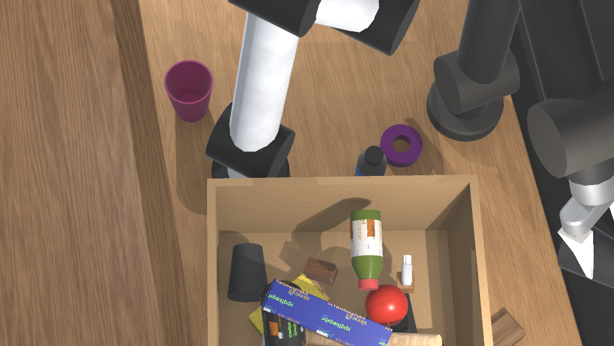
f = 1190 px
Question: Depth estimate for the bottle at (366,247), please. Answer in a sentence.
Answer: I'd say 177 cm.

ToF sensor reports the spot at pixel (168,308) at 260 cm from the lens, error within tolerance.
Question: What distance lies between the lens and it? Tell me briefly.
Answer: 260 cm.

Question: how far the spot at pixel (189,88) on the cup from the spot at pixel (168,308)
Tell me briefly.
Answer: 71 cm

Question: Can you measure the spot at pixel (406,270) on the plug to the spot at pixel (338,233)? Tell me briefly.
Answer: Straight line: 18 cm.

